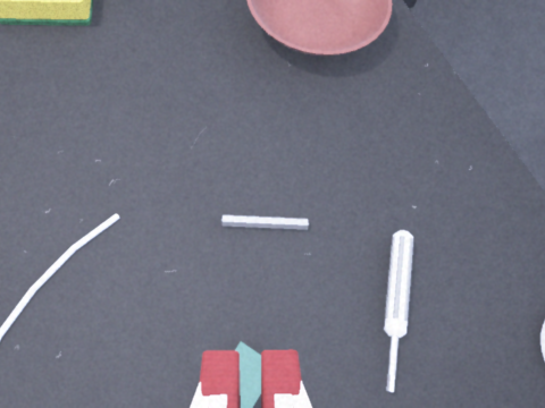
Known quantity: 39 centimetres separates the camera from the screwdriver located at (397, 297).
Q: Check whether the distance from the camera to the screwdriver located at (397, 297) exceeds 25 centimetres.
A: Yes.
